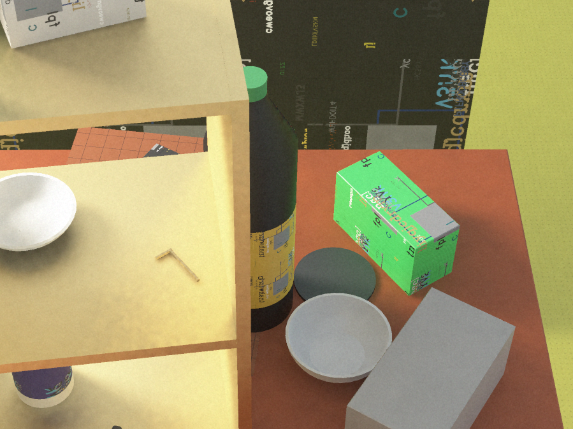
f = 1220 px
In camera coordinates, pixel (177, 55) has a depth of 79.3 centimeters.
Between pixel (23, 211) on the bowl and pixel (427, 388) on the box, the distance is 40.2 centimeters.
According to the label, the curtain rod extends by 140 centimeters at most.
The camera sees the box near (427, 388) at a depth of 113 centimeters.
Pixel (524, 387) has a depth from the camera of 123 centimeters.
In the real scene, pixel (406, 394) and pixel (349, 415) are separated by 5.6 centimeters, point to point.
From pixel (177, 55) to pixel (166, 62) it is 1 centimeter.
